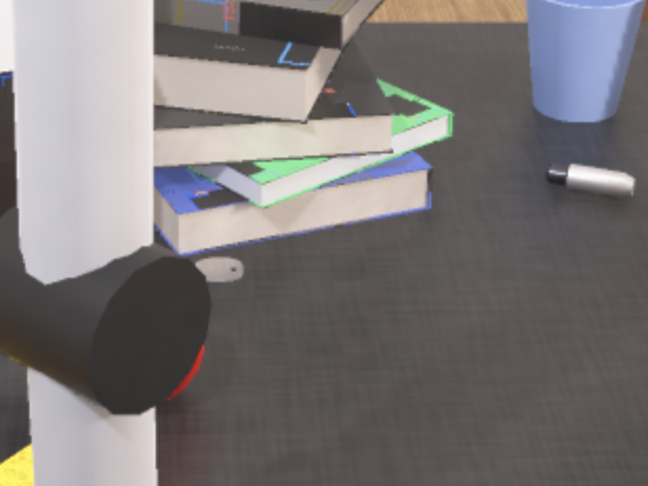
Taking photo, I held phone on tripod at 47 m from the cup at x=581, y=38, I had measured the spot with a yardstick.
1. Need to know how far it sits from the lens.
It looks closer to 47 inches, so I'd double-check that 47 m.
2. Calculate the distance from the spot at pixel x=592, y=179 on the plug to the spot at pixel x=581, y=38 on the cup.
4.5 inches
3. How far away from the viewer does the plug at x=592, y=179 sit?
44.4 inches
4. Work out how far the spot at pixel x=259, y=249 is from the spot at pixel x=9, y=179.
7.2 inches
